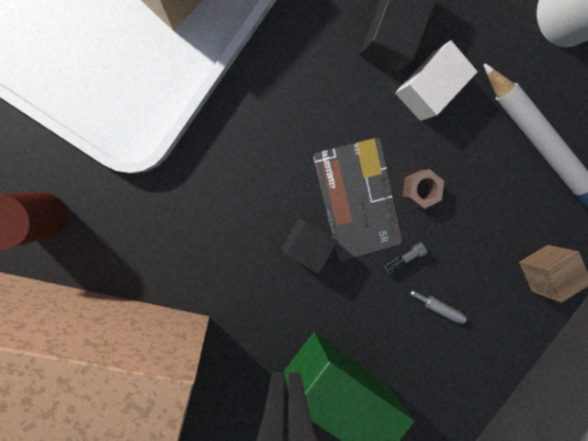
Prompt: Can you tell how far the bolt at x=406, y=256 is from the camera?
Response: 292 millimetres

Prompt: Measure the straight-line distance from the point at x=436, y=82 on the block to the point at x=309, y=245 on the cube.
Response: 147 millimetres

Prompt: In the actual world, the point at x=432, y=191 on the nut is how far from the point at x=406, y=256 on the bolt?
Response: 55 millimetres

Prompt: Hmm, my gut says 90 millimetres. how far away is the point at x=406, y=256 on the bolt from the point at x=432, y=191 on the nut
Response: 55 millimetres

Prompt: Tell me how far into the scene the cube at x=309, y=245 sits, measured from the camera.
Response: 262 millimetres

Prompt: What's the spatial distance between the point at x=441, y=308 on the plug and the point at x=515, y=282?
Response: 75 millimetres

